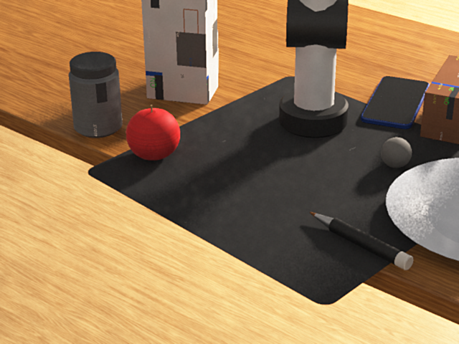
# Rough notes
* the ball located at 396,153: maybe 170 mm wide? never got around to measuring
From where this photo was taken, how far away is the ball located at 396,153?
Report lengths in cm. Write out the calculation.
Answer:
Actual size ≈ 3.9 cm
Opposite edges: (381, 153), (411, 153)
Size in the image = 411 - 381 = 30 px
Focal length ≈ 980 px
Distance = focal length * actual size / size in the image = 980 * 3.9 / 30 = 127.4 cm
